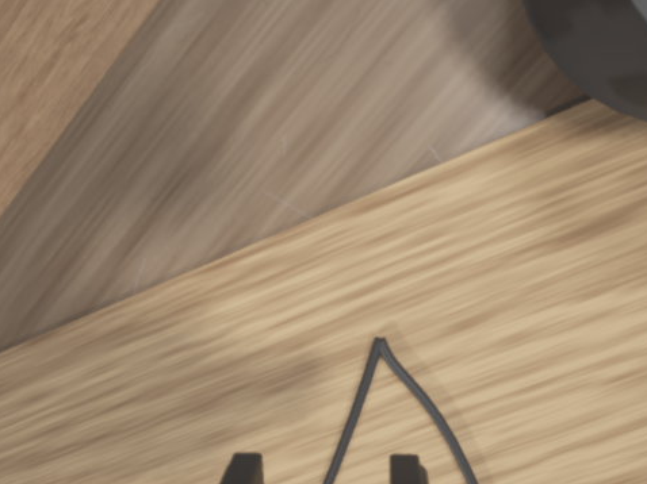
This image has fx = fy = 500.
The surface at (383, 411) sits 15.5 centimeters from the camera.
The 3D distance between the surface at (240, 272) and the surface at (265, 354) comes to 2.7 centimeters.
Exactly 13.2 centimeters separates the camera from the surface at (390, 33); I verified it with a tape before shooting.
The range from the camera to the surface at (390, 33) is 13.2 centimeters.
